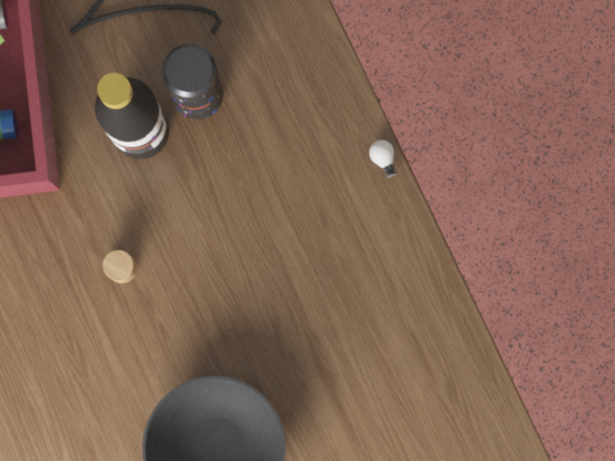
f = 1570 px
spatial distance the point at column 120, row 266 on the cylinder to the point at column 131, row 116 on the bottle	19 cm
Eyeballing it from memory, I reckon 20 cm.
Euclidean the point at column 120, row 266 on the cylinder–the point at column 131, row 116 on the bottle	19 cm
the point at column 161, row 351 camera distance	163 cm
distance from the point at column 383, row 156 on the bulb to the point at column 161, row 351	31 cm
